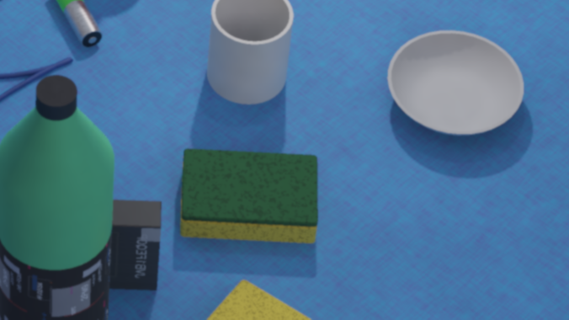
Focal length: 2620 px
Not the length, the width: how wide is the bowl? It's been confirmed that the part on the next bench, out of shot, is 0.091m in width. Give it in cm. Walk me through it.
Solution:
Distance from the camera ≈ 228.5 cm
Edge pixels: (388, 82), (523, 82)
Apparent span = 523 - 388 = 135 px
Actual span = distance from the camera · apparent span / focal length = 228.5 · 135 / 2620 = 11.8 cm
